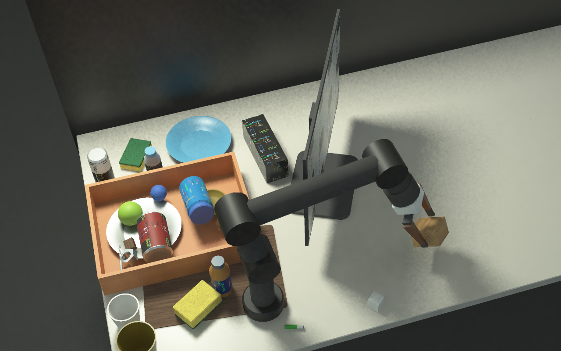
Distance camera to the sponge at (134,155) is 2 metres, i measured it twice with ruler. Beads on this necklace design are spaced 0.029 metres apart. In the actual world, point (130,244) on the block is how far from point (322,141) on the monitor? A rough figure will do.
Roughly 0.5 metres
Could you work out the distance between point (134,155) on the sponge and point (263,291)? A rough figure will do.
Roughly 0.6 metres
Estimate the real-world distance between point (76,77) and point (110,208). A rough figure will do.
Roughly 0.3 metres
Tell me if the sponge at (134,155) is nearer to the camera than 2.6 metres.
Yep
